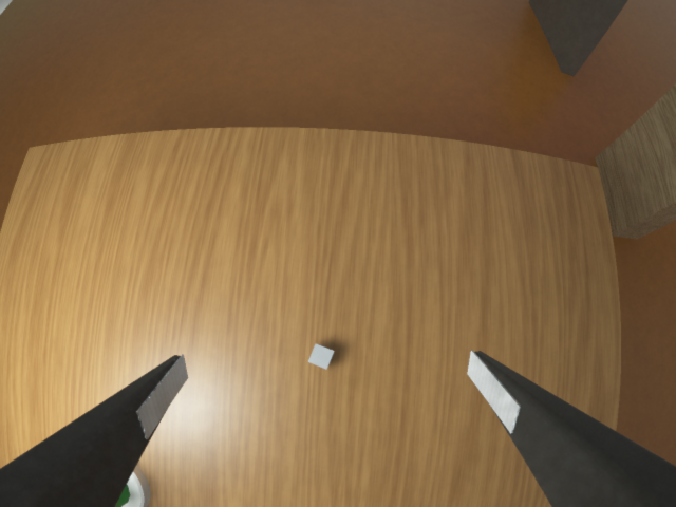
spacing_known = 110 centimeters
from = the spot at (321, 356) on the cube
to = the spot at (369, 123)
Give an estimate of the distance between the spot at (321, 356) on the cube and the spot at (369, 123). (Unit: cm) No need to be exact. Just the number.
110

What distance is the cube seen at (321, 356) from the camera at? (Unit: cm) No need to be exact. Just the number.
34

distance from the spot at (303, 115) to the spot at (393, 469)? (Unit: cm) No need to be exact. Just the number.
123

